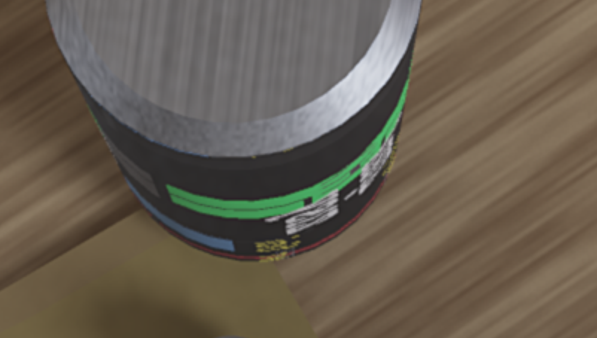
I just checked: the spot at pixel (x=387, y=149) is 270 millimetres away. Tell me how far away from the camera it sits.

270 millimetres.

